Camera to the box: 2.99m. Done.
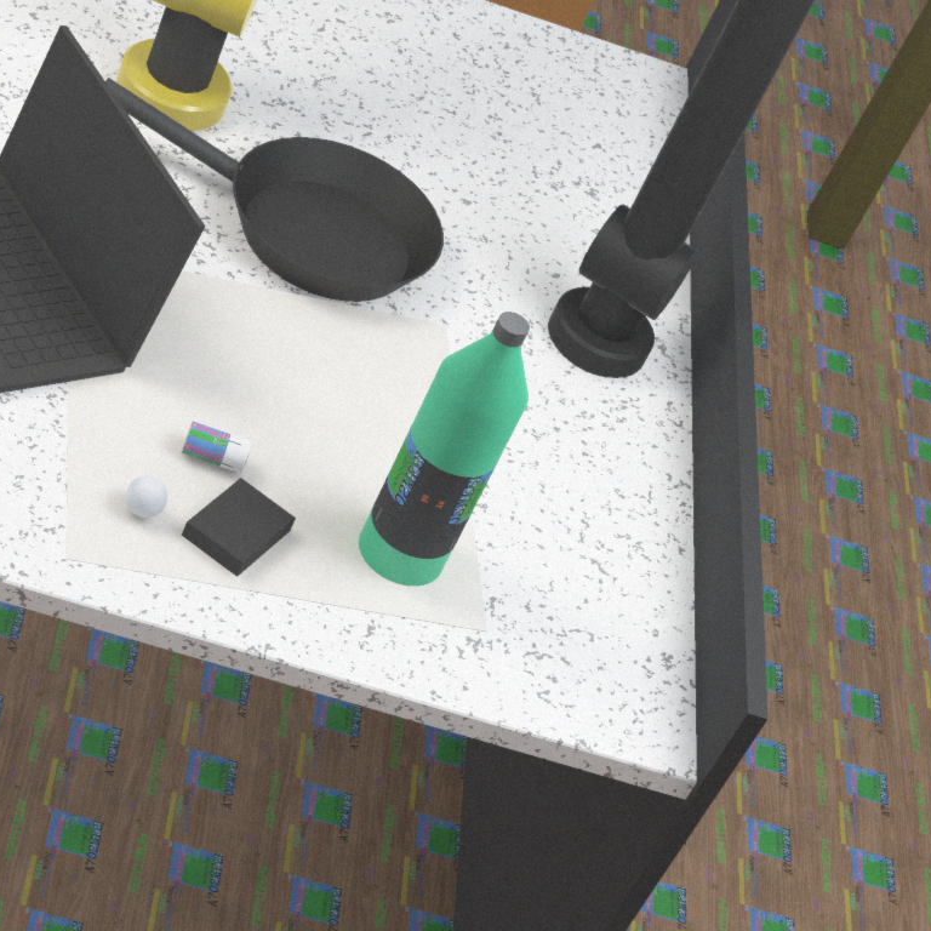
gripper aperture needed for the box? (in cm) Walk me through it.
Depth = 299.0 cm (given)
Edges: (209, 504), (268, 549)
Size in the image = √((268 - 209)² + (549 - 504)²) = 74 px
Focal length ≈ 2680 px
True size = depth × size in the image / focal length = 299.0 × 74 / 2680 = 8.3 cm
